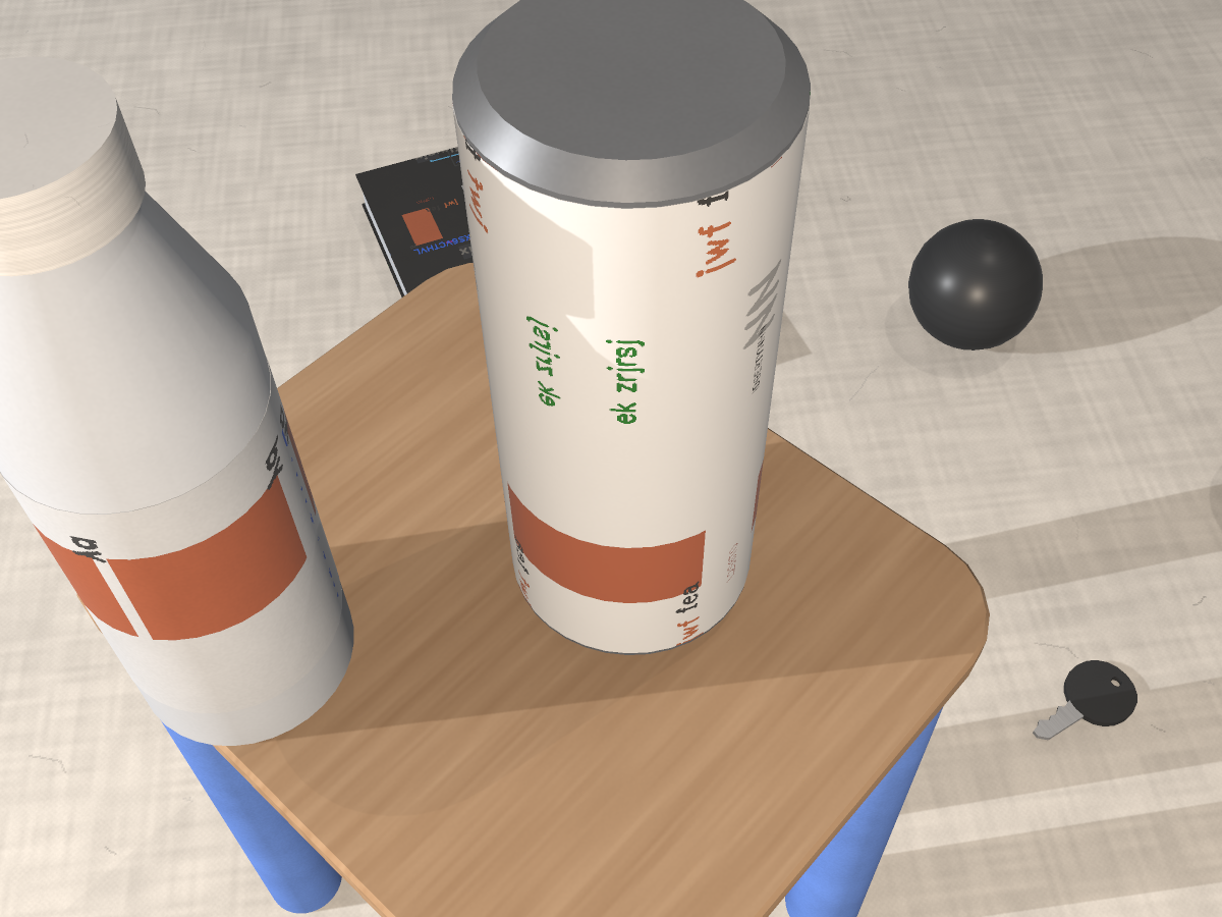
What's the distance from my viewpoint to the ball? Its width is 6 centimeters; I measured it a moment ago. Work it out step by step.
Physical span ≈ 6.0 cm (from the question)
Edges: (908, 284), (1042, 284)
Span in the image = 1042 − 908 = 134 px
Focal length ≈ 1320 px
Depth = focal length × physical span / span in the image = 1320 × 6.0 / 134 = 59.1 cm
